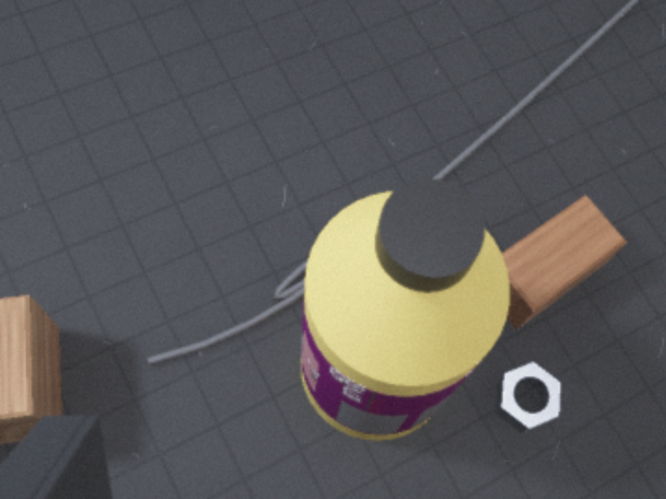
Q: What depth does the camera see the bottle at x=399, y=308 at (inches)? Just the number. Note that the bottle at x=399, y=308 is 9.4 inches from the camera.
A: 9.4
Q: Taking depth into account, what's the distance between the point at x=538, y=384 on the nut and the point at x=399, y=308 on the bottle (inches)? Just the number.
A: 5.8
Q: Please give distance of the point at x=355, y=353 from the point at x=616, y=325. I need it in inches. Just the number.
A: 7.1
